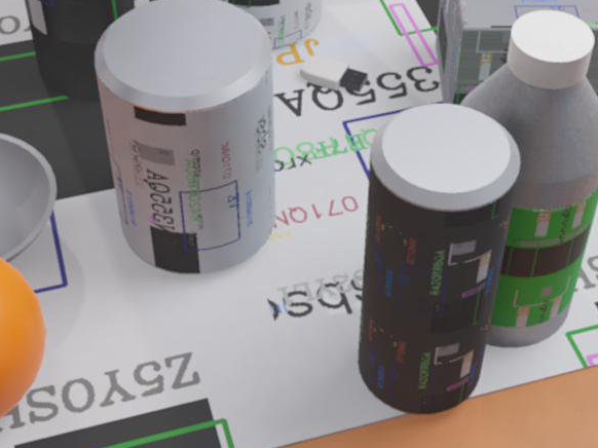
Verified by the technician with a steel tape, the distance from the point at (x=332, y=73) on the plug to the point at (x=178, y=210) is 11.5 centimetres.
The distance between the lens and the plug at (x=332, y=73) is 45.3 centimetres.
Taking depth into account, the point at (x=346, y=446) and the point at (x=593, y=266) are 10.9 centimetres apart.
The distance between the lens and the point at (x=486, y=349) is 37.1 centimetres.
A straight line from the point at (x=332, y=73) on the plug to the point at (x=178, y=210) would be 11.5 centimetres long.
